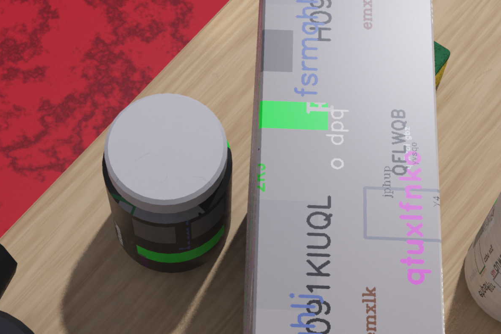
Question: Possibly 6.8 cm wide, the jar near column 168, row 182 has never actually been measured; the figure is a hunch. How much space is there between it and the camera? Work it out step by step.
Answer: Real size ≈ 6.4 cm
Edge pixels: (108, 196), (232, 168)
Size in the image = sqrt((232 - 108)^2 + (196 - 168)^2) = 127 px
Focal length ≈ 1170 px
Depth = focal length * real size / size in the image = 1170 * 6.4 / 127 = 59.0 cm
